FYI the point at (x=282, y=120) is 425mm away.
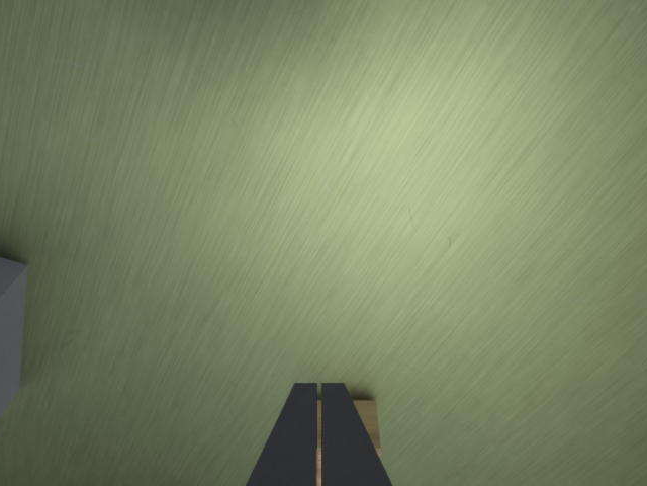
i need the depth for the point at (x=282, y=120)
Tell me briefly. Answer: You said it's 425mm.
